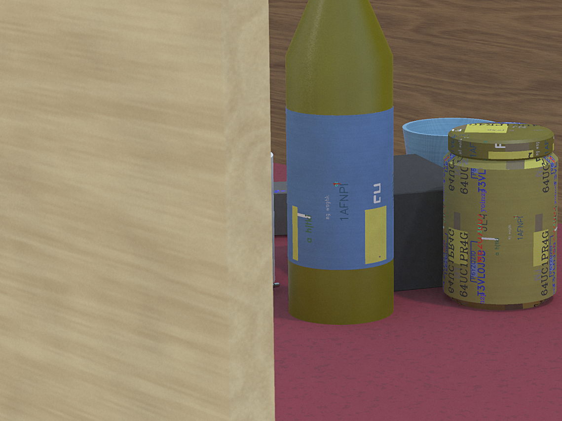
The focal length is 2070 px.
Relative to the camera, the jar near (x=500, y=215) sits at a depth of 147 centimetres.
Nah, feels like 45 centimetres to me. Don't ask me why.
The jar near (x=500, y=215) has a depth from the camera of 147 centimetres.
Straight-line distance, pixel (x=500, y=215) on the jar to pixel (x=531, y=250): 3.6 centimetres.
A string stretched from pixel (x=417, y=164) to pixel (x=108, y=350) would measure 90.8 centimetres.
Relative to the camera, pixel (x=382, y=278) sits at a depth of 146.6 centimetres.
